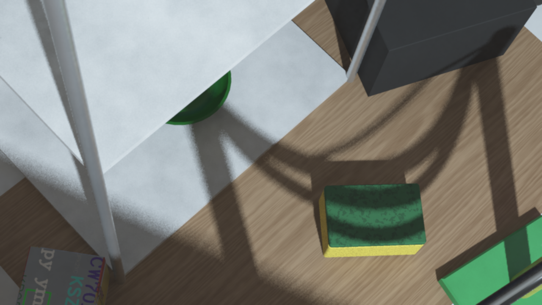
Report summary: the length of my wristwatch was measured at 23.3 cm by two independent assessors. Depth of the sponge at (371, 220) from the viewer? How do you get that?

True size ≈ 9.3 cm
Edge pixels: (320, 221), (423, 218)
Size in pixels = √((423 - 320)² + (221 - 218)²) = 103 px
Focal length ≈ 900 px
Distance = focal length × true size / size in pixels = 900 × 9.3 / 103 = 81.3 cm
